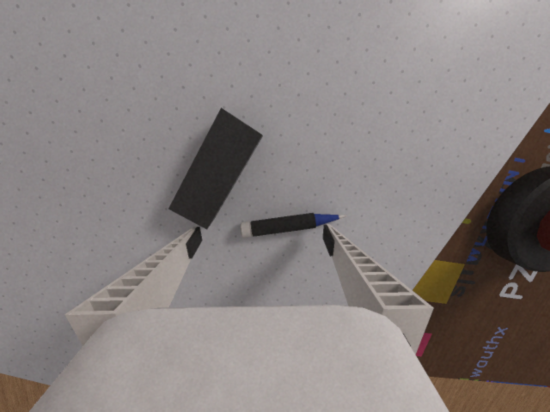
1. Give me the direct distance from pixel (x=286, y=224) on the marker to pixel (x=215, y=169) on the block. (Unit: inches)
3
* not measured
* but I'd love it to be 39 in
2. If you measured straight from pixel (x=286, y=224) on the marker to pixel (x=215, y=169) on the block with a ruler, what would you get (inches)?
3
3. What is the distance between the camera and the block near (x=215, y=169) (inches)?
6
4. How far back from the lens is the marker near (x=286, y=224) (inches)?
7
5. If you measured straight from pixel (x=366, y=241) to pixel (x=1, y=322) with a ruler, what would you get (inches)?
14
